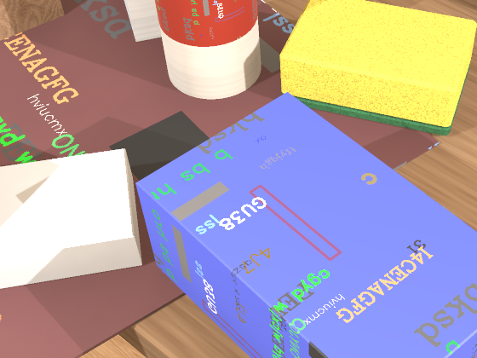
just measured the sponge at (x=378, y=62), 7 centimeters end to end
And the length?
7 centimeters end to end.
